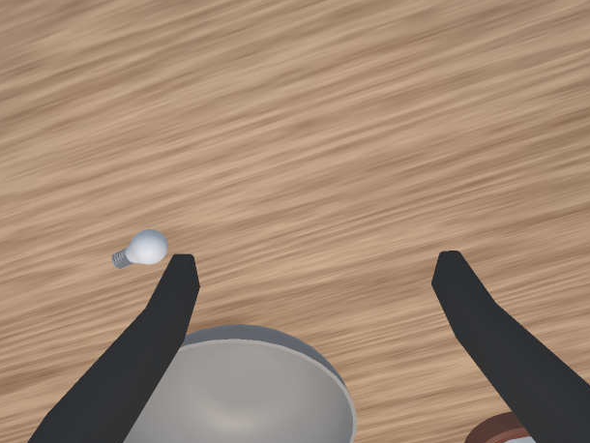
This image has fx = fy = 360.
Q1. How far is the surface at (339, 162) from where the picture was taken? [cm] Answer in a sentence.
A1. The camera sees the surface at (339, 162) at a depth of 24.6 cm.

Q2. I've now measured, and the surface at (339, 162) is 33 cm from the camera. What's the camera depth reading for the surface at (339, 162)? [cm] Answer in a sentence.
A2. The scene depth at the surface at (339, 162) is 33 cm.

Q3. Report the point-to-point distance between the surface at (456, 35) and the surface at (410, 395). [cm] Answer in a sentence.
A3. Measured in 3D, the distance from the surface at (456, 35) to the surface at (410, 395) is 40.2 cm.

